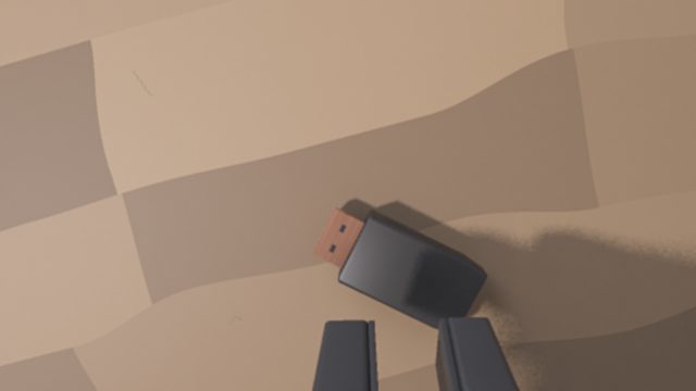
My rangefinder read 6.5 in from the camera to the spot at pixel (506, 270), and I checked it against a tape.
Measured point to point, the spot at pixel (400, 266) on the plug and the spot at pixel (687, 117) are 3.6 in apart.
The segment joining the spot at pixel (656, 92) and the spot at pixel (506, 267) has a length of 2.5 in.
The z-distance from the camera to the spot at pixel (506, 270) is 6.5 in.
